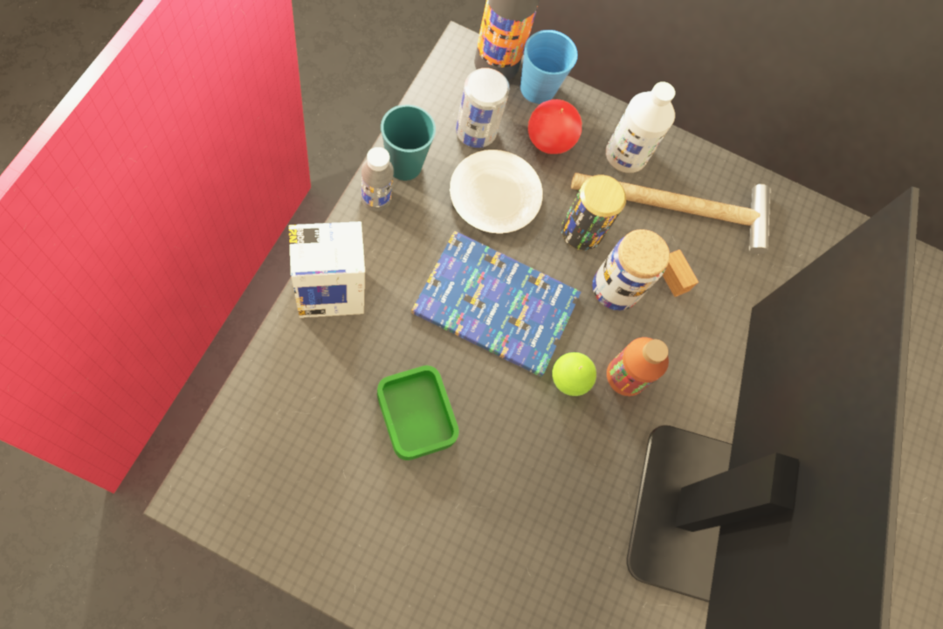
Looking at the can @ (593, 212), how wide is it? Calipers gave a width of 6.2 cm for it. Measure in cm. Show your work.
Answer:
Actual size ≈ 6.2 cm (your figure)
There's nothing to calculate: the width is 6.2 cm.
